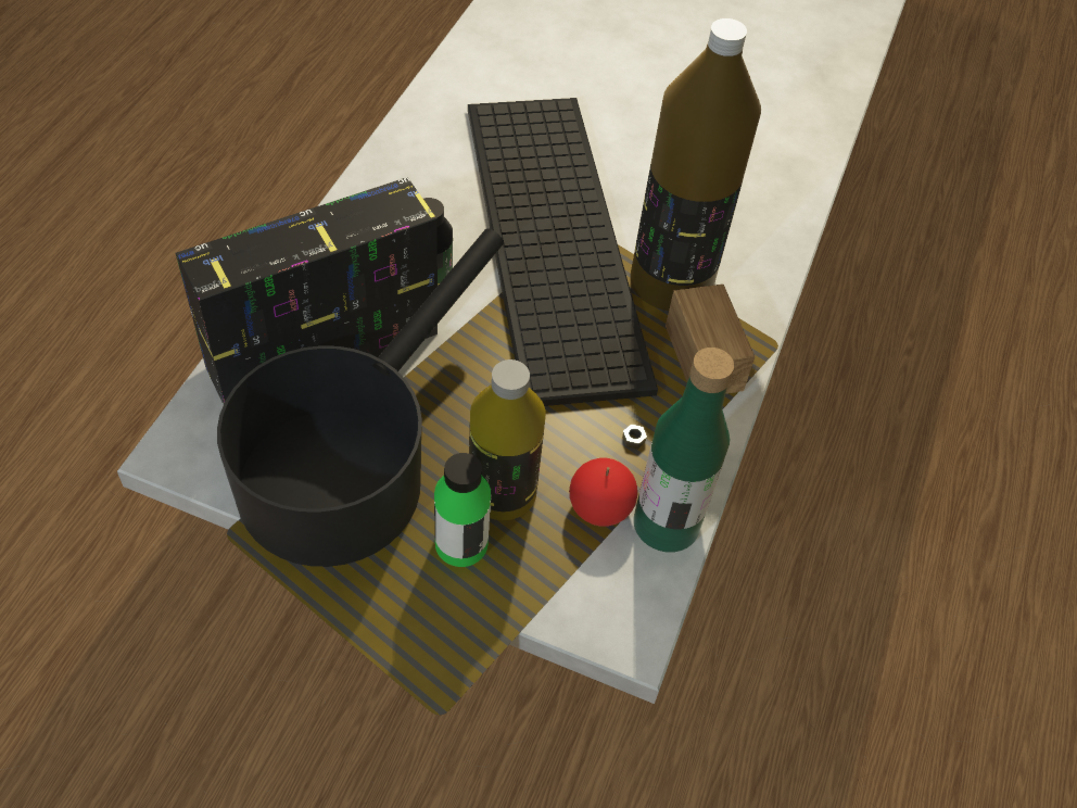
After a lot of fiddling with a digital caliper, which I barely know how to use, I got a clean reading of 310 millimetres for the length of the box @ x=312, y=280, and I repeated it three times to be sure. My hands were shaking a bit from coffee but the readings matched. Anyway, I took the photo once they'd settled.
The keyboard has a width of 182 millimetres.
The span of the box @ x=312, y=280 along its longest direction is 310 millimetres.
